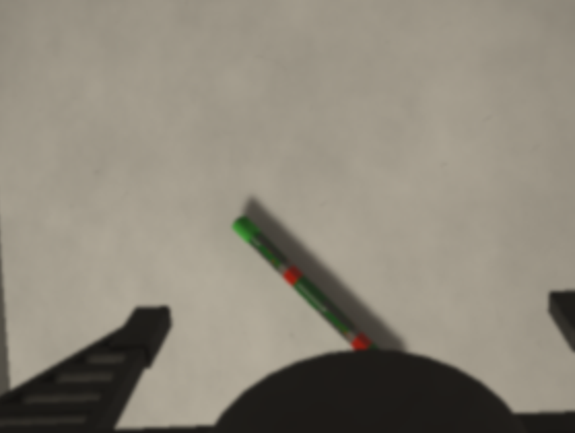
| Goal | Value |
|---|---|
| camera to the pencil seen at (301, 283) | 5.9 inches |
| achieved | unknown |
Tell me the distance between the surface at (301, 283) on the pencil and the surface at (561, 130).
around 6.3 inches
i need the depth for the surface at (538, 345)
around 11.1 inches
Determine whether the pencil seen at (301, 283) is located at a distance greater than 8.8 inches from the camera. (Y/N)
Y
